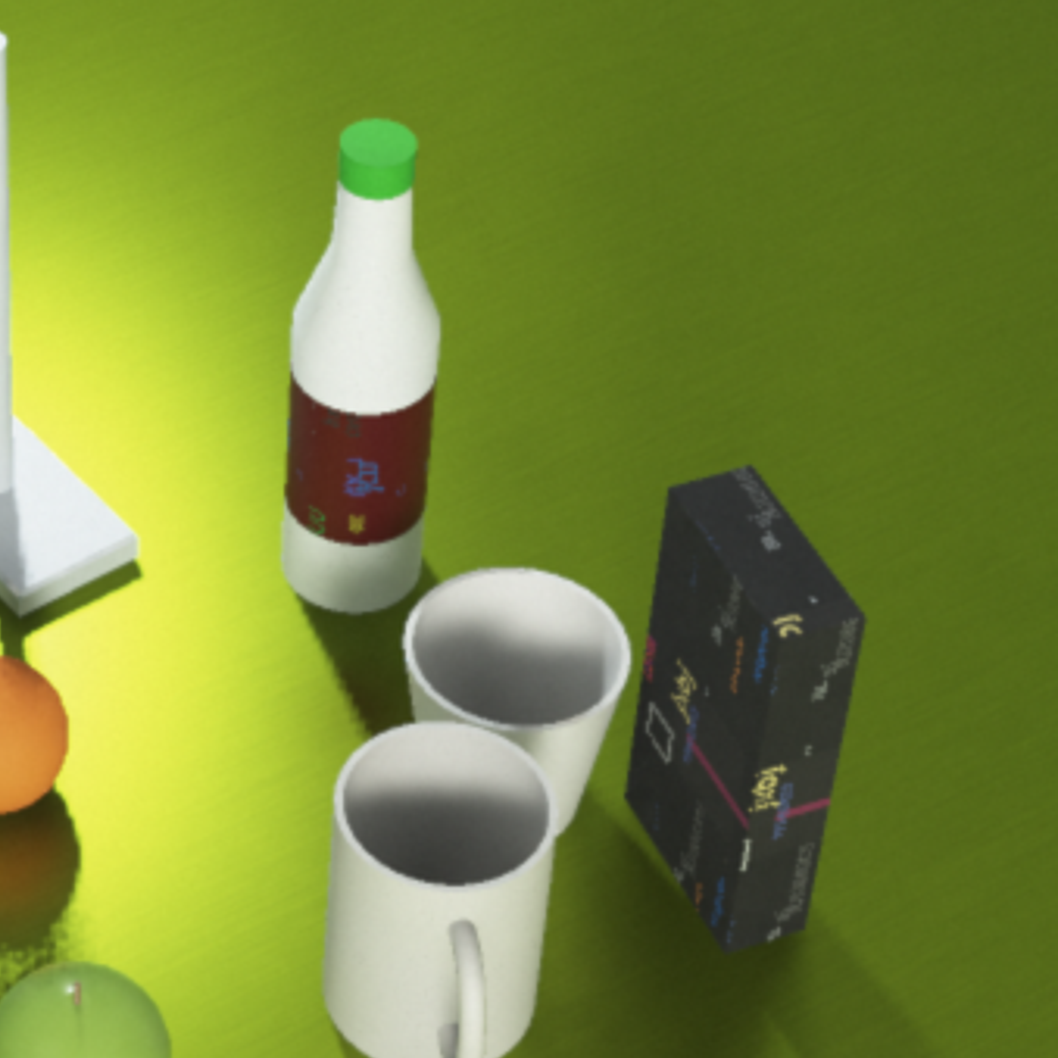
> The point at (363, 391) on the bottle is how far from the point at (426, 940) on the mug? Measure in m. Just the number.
0.24
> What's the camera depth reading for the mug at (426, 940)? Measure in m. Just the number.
1.27
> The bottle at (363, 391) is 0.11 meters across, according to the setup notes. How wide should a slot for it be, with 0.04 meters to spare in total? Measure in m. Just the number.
0.15
